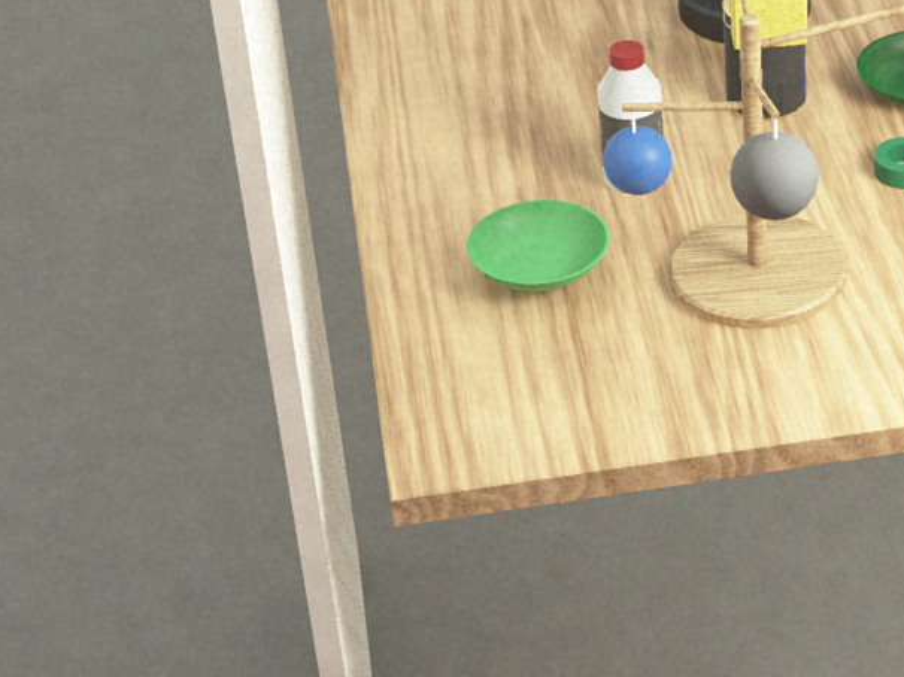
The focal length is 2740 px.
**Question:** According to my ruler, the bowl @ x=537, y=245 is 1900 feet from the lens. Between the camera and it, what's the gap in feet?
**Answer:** That 1900 feet doesn't fit this picture. I'd estimate 7.7 feet.

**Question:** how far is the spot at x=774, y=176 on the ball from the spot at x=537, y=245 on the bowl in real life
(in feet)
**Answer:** approximately 1.3 feet

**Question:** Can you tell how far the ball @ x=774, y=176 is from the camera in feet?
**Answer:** approximately 6.6 feet

